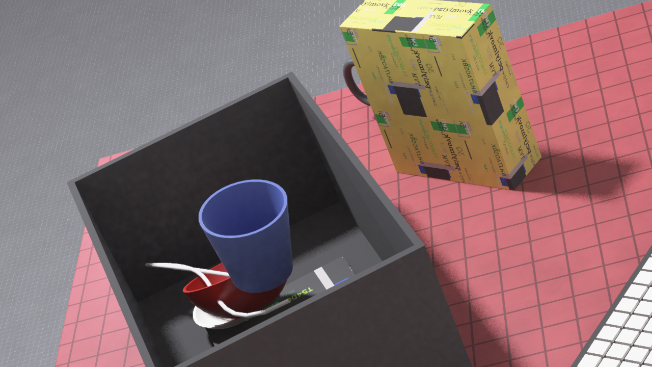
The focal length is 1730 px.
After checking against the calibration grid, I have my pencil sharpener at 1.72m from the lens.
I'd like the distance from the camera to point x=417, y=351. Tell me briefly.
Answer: Roughly 1.53m.
